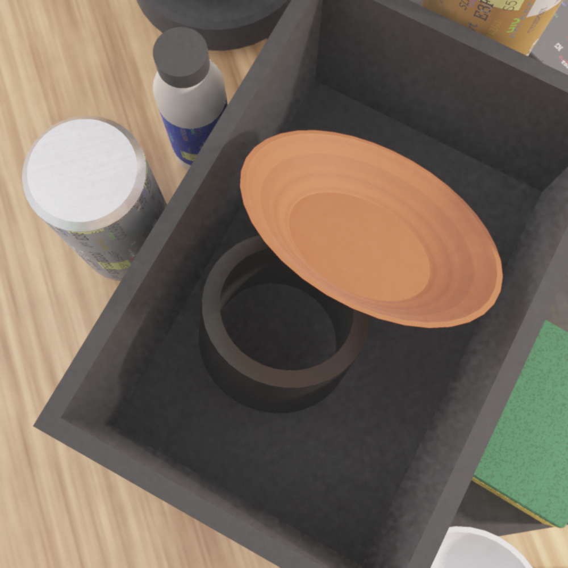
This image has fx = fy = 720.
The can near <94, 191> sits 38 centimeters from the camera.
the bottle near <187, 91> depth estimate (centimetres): 40.8
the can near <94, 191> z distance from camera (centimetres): 38
